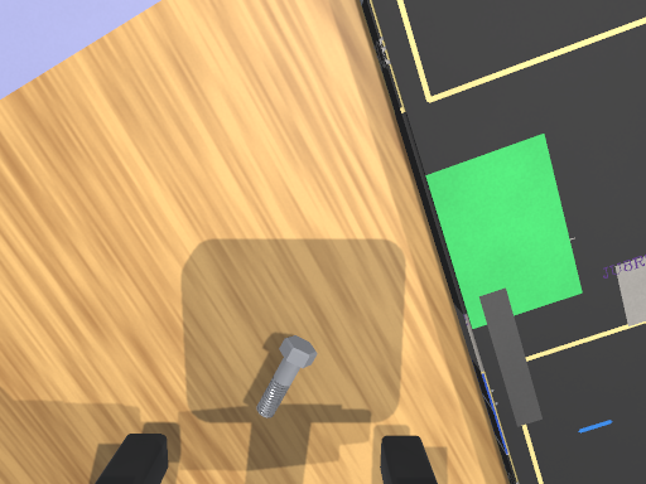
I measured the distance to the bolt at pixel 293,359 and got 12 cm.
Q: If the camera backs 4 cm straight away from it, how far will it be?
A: 16 cm.
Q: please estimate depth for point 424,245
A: 12.3 cm.
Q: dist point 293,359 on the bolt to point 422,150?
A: 6.6 cm.
